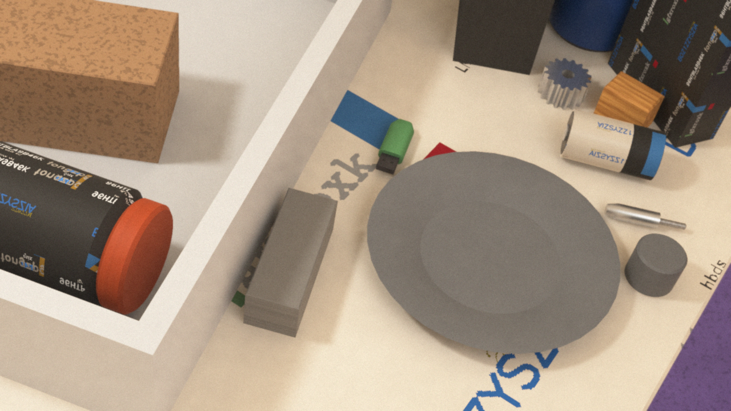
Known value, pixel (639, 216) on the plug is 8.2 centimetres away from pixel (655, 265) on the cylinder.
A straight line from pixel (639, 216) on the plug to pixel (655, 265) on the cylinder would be 8.2 centimetres long.
